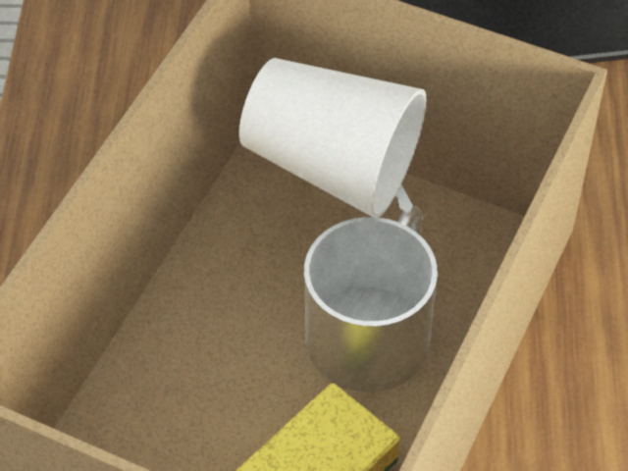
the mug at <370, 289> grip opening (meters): 0.083
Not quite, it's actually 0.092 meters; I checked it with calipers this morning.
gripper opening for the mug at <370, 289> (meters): 0.092
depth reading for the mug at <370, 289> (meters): 1.209
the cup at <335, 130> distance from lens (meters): 1.092
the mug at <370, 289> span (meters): 0.131
